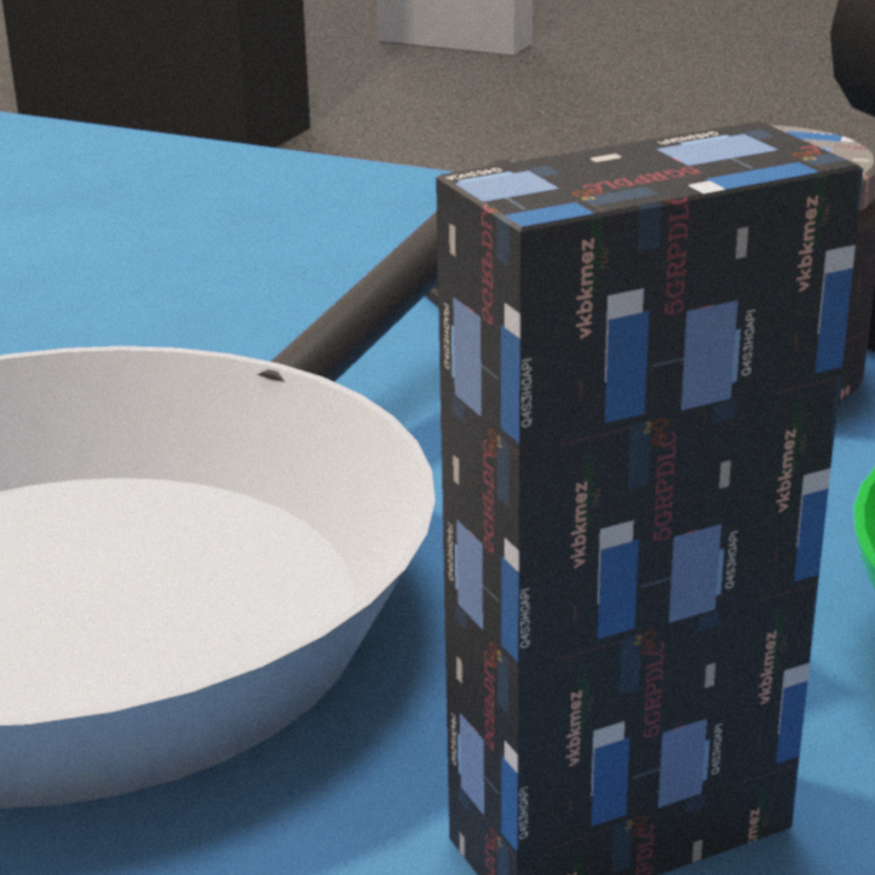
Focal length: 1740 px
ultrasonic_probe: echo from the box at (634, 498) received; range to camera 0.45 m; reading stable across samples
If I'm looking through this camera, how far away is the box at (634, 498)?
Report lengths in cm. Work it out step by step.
Depth = 45.0 cm (as stated)
No estimate is needed, so the answer is 45.0 cm.
